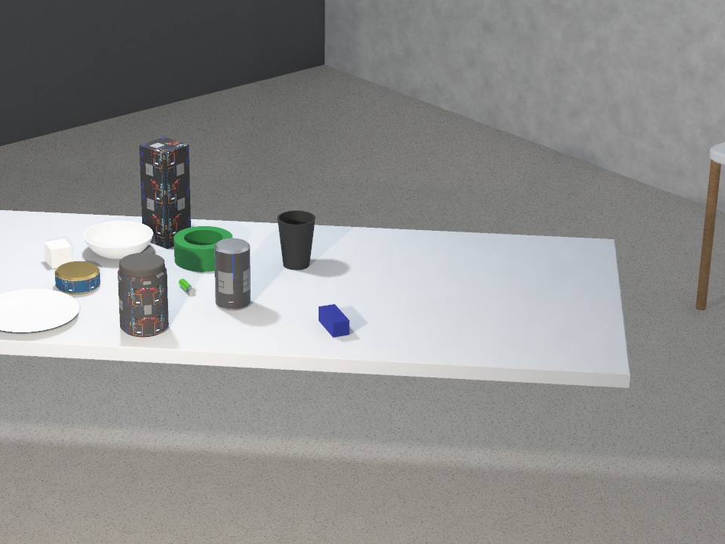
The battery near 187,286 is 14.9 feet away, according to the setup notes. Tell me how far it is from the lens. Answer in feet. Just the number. 14.9
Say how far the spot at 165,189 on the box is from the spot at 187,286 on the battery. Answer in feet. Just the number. 1.1
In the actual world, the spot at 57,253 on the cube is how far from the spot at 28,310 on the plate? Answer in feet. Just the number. 0.9
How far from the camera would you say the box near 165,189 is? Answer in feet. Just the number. 15.5
